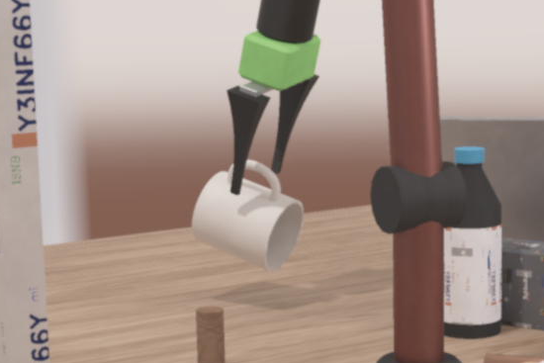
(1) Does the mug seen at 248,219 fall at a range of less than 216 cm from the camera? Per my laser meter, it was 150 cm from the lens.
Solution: yes
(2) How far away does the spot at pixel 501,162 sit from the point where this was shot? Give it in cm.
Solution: 153.4 cm
